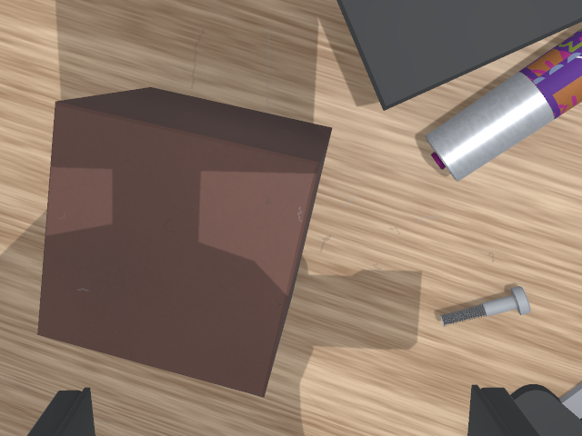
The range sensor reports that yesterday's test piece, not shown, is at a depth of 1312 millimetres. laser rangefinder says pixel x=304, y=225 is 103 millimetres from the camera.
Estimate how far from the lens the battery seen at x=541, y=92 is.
127 millimetres.
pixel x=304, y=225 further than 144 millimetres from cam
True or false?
False.
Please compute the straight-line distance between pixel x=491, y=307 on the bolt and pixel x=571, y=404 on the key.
39 millimetres.
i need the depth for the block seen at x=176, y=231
106 millimetres.
